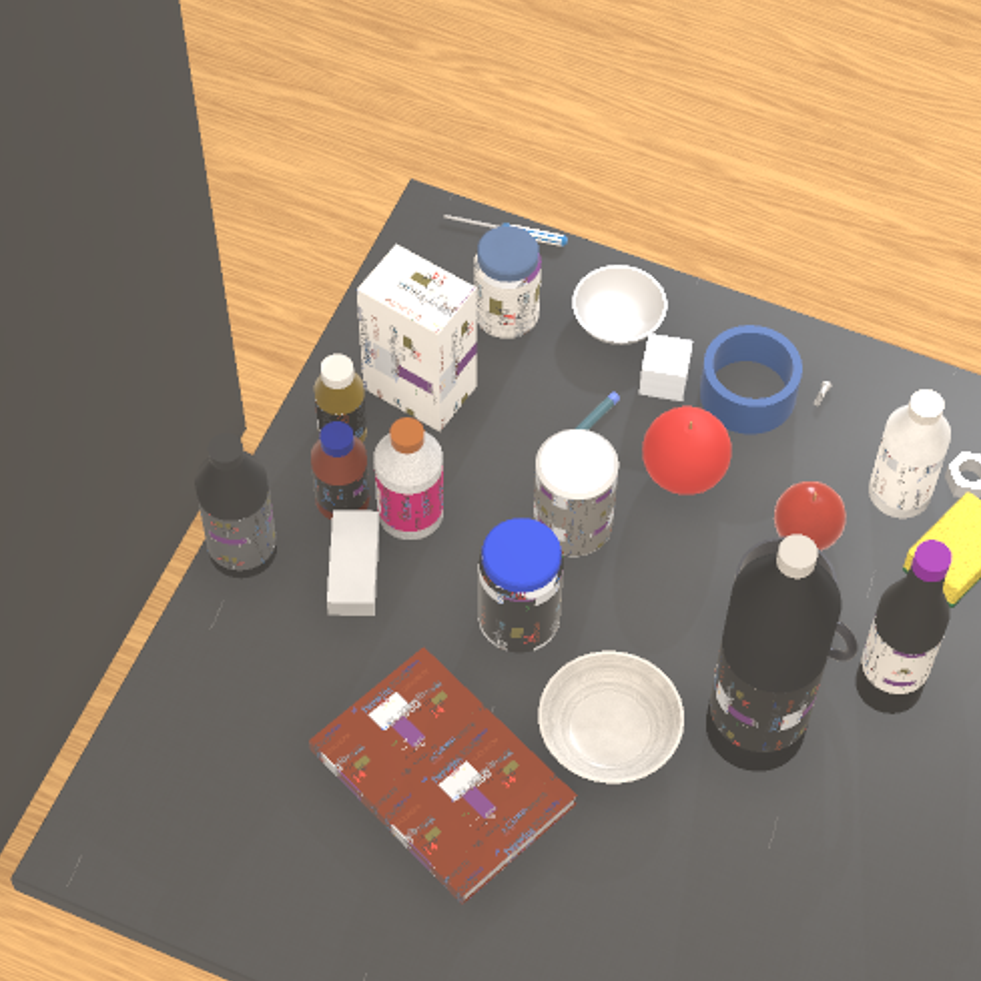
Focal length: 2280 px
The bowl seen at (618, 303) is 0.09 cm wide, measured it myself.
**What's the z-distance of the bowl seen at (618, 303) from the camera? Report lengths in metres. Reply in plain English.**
Looks like 2.25 meters.

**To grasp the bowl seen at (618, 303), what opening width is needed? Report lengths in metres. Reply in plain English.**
I think there's been a mix-up: it looks like 0.09 meters, not 0.09 cm.

